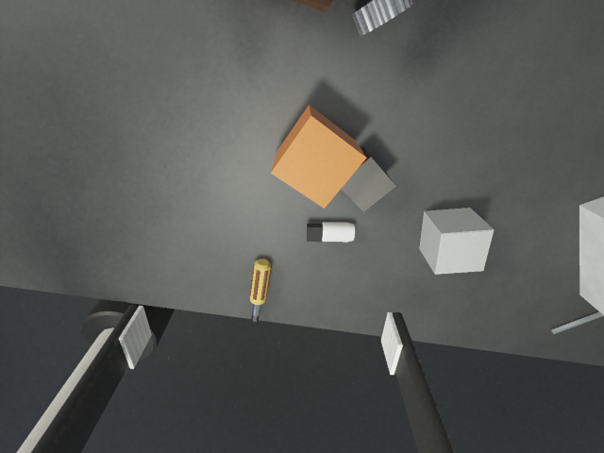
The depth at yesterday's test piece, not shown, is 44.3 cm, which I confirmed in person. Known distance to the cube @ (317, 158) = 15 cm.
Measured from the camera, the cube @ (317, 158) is 15 cm away.
